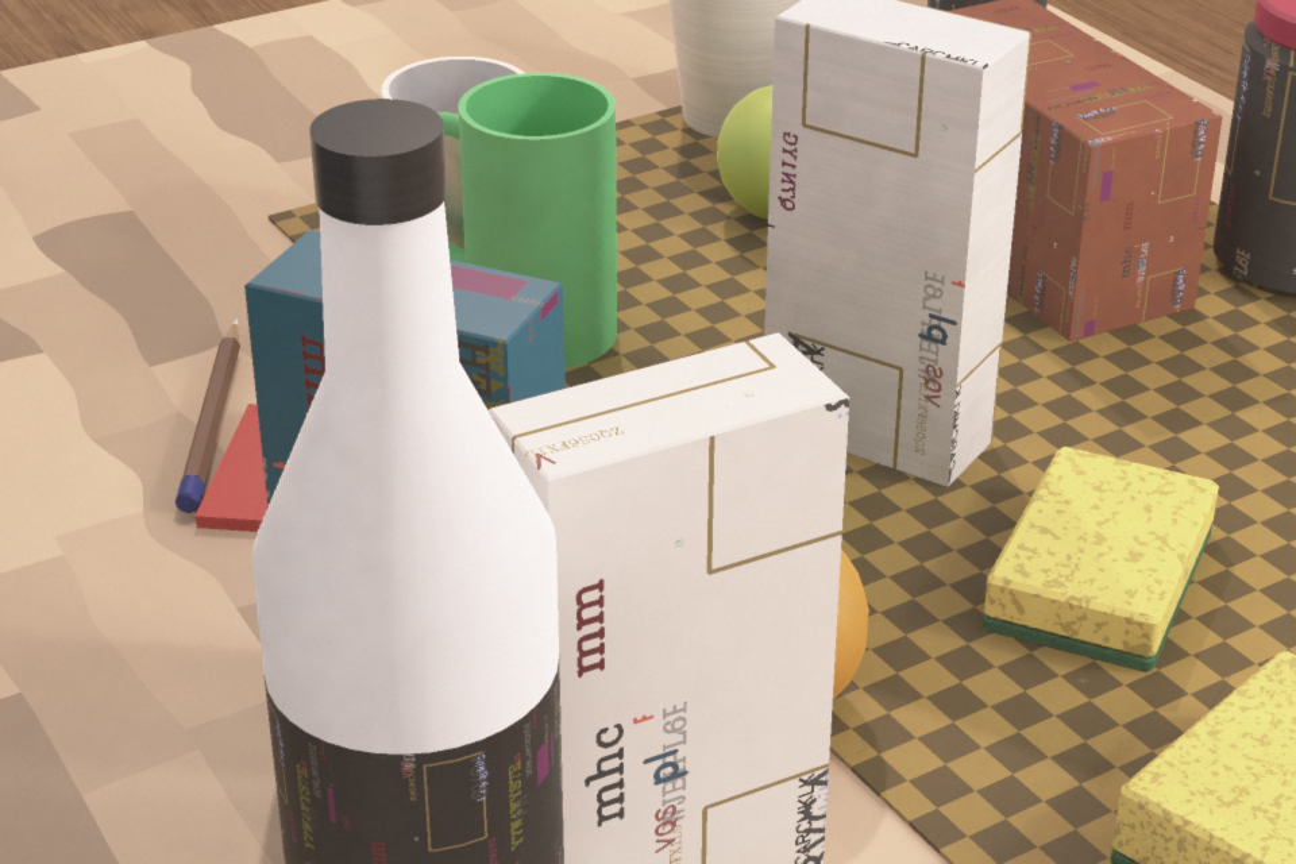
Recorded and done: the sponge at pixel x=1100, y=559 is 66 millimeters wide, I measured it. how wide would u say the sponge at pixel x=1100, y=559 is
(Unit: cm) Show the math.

Actual size = 6.6 cm (as stated)
So the width is 6.6 cm.
